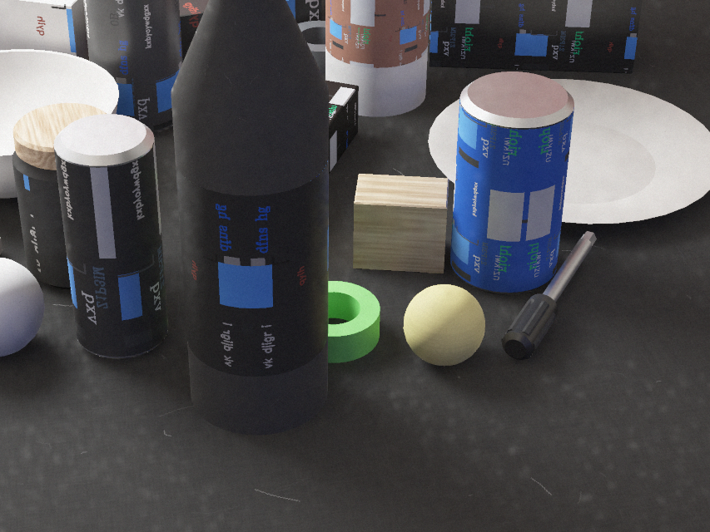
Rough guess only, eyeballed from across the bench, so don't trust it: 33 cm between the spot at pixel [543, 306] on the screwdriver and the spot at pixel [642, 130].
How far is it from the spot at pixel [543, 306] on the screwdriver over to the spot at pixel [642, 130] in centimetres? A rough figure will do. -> 25 cm
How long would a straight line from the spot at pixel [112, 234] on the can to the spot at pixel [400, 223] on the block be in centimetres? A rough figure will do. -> 19 cm
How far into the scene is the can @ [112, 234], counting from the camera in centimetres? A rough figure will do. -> 77 cm
